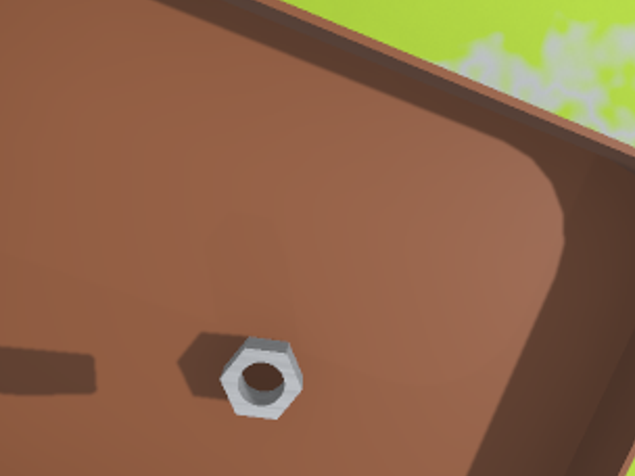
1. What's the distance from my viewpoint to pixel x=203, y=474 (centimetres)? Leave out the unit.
19.6
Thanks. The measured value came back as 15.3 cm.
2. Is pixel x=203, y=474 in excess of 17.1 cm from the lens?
No.
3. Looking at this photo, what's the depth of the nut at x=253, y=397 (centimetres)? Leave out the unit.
14.5
